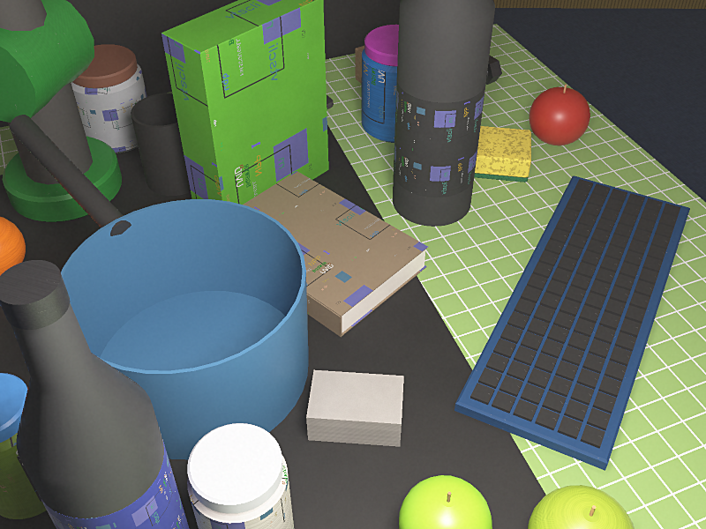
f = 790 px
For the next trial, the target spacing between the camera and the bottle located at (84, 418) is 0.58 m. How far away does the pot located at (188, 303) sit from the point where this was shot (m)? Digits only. 0.773
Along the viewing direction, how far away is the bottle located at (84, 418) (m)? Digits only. 0.414
